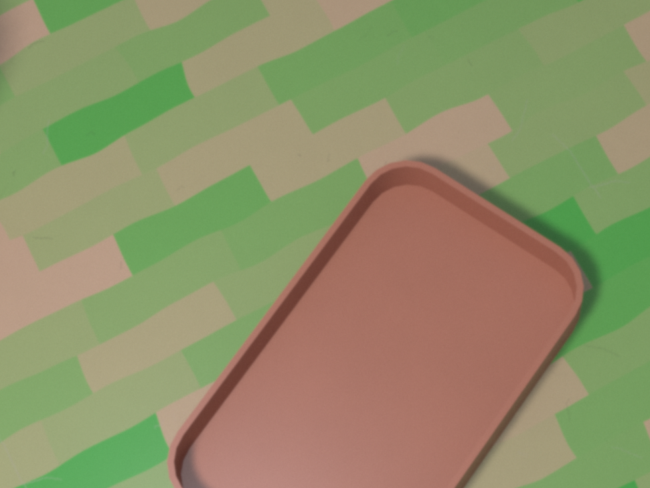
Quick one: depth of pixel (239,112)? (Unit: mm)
1301 mm
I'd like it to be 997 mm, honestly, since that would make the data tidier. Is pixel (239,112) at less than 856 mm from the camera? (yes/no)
no
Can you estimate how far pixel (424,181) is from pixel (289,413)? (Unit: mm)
169 mm
